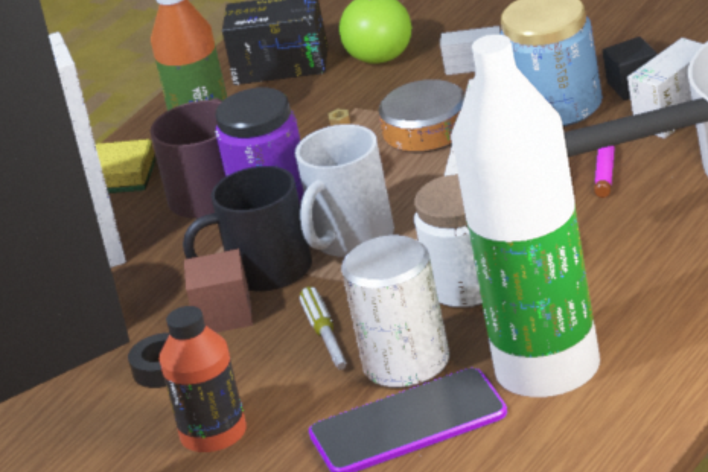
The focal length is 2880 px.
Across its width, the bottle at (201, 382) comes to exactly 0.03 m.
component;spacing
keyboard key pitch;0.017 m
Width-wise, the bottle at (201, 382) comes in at 0.03 m.
